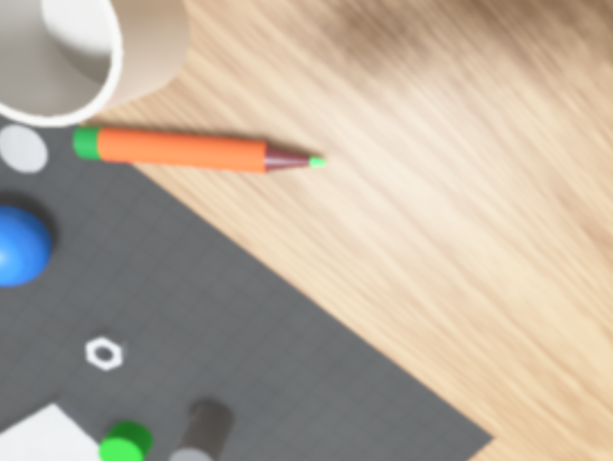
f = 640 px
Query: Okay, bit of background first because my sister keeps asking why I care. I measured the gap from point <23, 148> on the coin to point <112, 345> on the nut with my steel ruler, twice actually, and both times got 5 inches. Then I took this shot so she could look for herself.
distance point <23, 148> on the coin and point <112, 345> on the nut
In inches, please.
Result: 5
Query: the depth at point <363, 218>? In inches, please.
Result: 15.5
